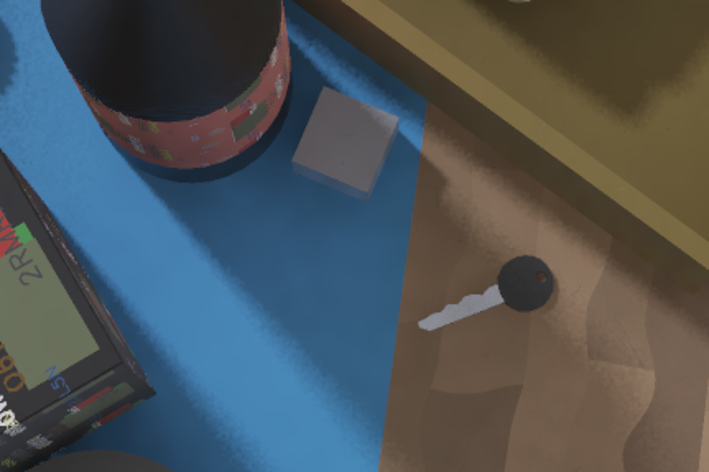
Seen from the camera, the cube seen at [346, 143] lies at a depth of 115 cm.
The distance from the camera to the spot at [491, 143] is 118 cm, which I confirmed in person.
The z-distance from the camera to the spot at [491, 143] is 118 cm.
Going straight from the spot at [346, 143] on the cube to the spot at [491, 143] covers 6 cm.
